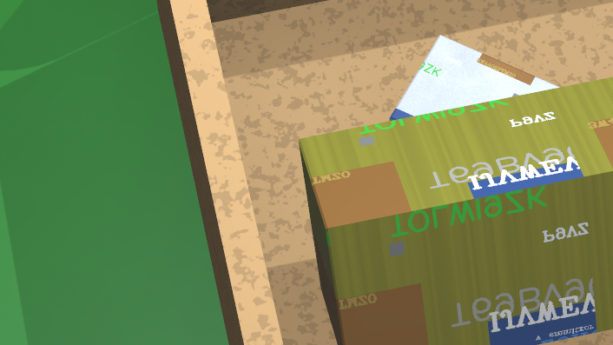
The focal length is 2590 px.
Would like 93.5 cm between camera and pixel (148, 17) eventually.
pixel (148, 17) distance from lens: 112.9 cm
